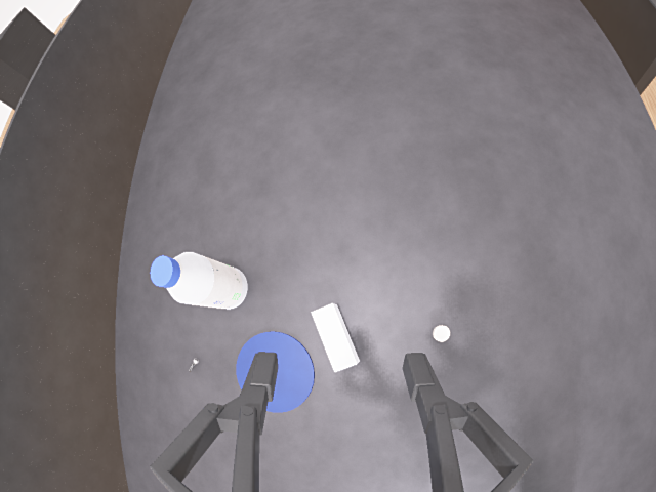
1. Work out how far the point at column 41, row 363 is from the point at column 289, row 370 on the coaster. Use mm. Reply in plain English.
535 millimetres
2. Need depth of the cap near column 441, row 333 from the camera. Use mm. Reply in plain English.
Its depth is about 330 millimetres.
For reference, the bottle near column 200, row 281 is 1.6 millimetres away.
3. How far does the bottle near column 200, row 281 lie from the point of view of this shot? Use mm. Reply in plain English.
1.6 millimetres can't be right. It looks like about 311 millimetres.
